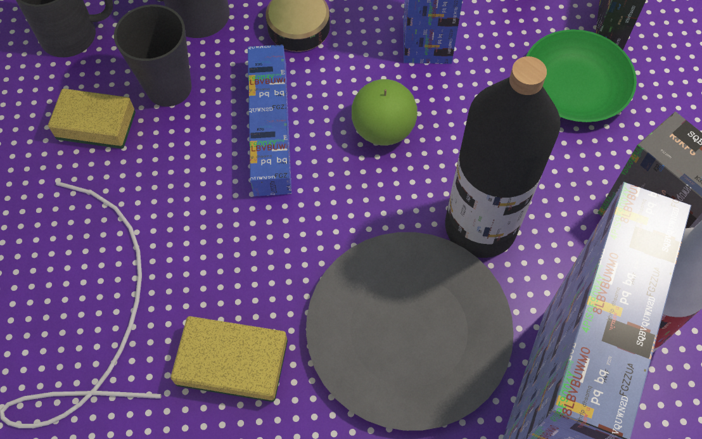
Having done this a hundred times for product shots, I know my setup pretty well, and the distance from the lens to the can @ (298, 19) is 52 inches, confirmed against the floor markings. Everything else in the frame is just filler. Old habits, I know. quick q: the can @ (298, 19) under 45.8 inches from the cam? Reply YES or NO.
NO

